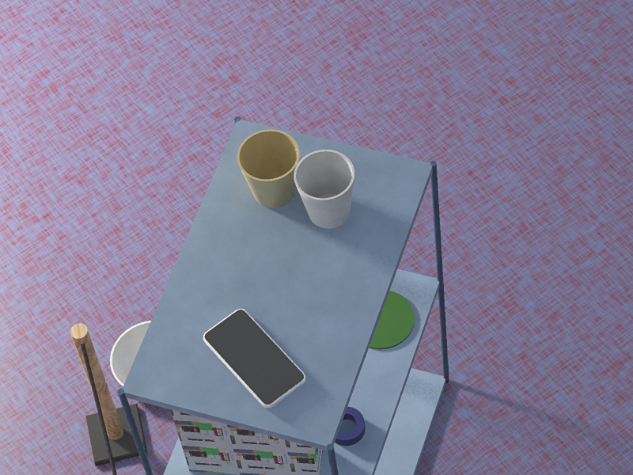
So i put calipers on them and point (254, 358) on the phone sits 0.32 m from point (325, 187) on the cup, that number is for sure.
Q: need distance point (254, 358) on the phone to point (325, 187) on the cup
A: 0.32 m
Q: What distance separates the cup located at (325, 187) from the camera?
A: 3.26 m
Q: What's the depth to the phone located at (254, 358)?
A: 3.12 m
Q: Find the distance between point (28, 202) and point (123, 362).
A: 0.46 m
